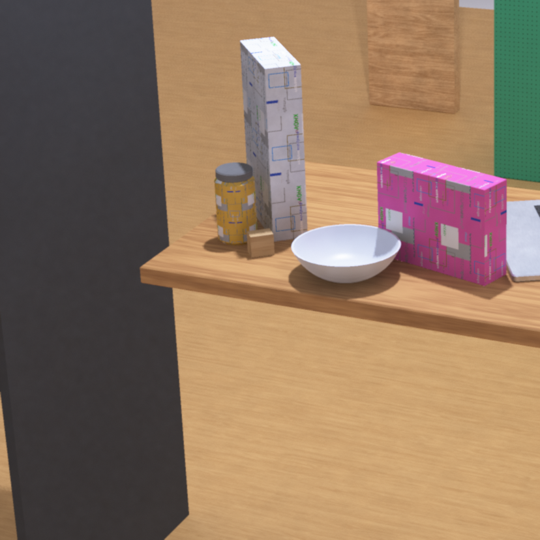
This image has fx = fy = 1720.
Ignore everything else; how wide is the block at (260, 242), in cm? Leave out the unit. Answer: 4
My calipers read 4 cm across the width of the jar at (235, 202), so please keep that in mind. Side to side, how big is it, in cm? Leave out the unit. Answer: 4
